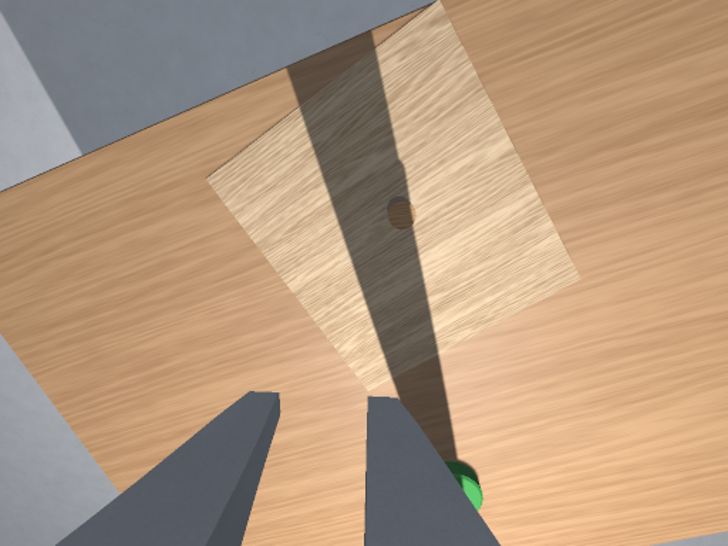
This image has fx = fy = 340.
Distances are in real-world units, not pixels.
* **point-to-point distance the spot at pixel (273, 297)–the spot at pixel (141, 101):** 1015 mm.
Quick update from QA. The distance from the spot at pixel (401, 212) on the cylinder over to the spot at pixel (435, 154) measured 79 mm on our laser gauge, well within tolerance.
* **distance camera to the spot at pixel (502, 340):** 402 mm.
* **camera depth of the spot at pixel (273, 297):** 398 mm.
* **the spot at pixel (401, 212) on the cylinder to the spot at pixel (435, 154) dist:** 79 mm.
